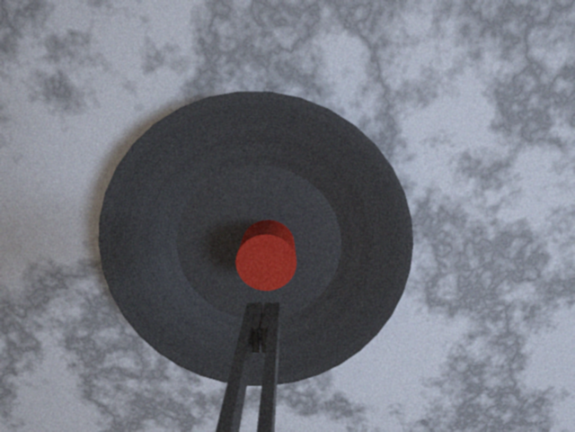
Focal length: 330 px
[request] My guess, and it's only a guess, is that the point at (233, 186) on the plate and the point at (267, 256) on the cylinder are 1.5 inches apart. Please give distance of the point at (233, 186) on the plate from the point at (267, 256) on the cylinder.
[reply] ~2 inches
